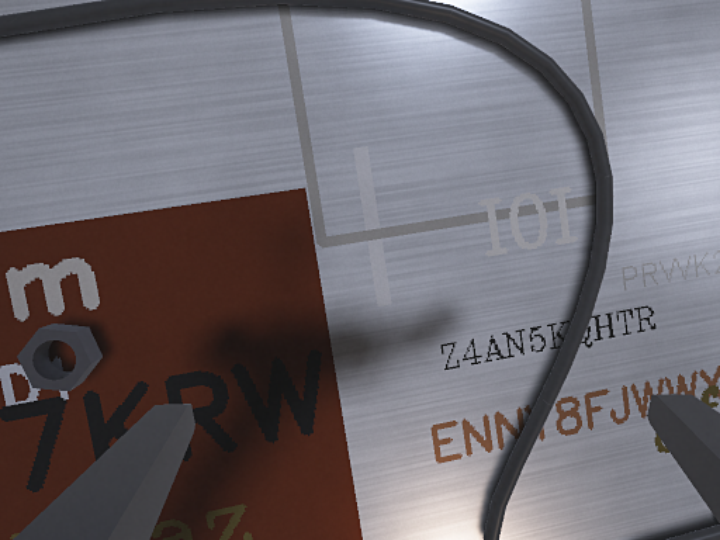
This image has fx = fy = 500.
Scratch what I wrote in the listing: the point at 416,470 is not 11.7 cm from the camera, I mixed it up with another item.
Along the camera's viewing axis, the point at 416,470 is 18.8 cm out.
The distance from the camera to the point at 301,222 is 17.7 cm.
